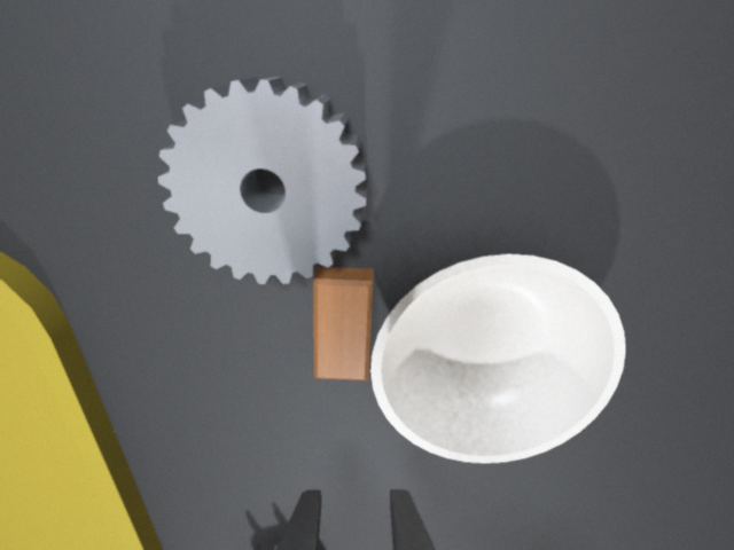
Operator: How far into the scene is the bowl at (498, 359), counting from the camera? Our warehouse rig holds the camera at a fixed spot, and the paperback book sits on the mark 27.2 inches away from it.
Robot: 6.6 inches
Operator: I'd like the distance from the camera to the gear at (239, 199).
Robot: 5.1 inches
